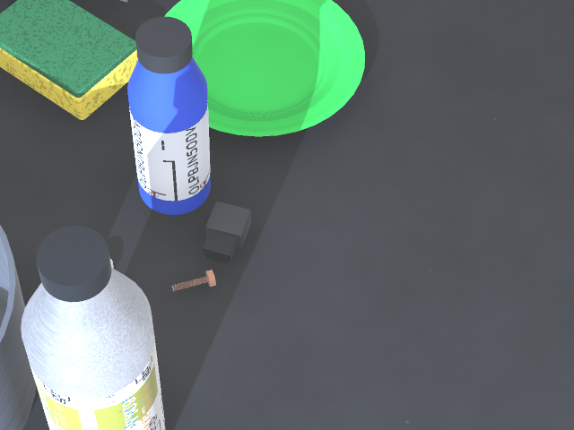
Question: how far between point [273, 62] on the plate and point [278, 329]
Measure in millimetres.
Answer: 204

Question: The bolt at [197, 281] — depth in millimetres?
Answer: 693

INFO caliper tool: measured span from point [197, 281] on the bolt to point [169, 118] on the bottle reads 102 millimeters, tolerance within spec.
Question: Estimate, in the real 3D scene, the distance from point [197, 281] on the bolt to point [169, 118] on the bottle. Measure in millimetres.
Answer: 102

